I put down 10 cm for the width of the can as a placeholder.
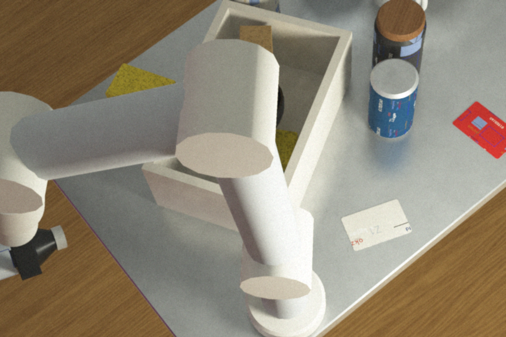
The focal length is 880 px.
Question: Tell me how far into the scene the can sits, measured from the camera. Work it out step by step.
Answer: Physical size ≈ 6.3 cm
Edges: (369, 96), (415, 100)
Size in pixels = √((415 − 369)² + (100 − 96)²) = 46 px
Depth = focal length × physical size ÷ size in pixels = 880 × 6.3 ÷ 46 = 120.5 cm
